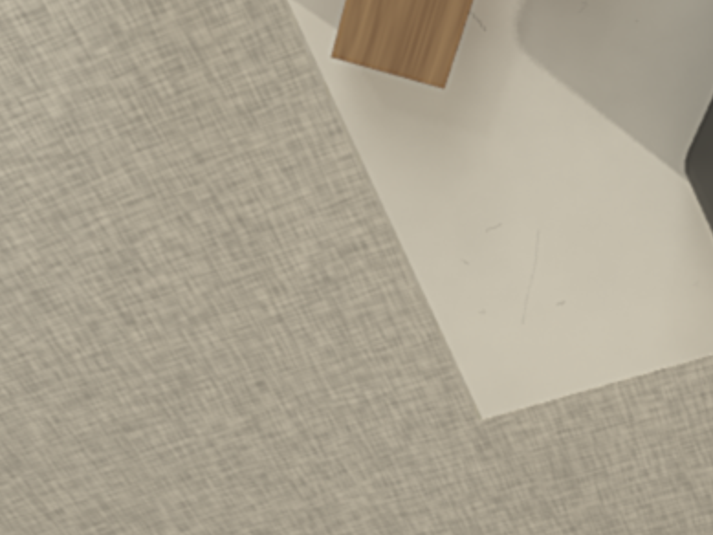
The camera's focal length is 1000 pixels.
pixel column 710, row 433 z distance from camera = 130.7cm
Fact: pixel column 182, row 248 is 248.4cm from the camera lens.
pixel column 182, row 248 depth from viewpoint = 248.4cm
